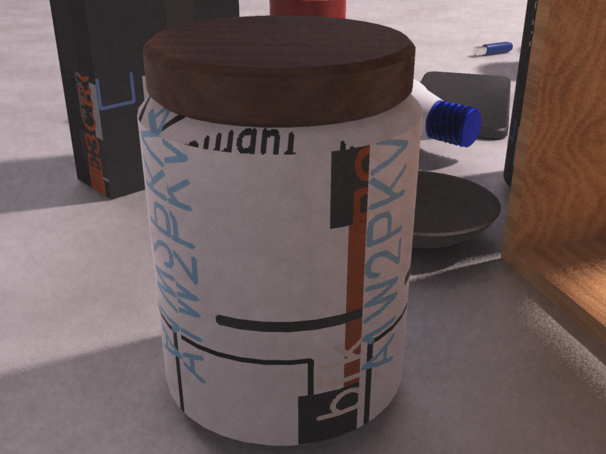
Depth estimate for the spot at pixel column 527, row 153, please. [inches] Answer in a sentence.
The camera sees the spot at pixel column 527, row 153 at a depth of 11.6 inches.
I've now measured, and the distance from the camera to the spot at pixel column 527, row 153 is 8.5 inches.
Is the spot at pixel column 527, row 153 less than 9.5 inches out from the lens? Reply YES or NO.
YES
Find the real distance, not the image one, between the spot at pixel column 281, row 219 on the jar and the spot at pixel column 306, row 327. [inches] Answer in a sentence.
A straight line from the spot at pixel column 281, row 219 on the jar to the spot at pixel column 306, row 327 would be 1 inch long.
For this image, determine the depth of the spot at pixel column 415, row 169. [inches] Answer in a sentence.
Seen from the camera, the spot at pixel column 415, row 169 lies at a depth of 5.7 inches.
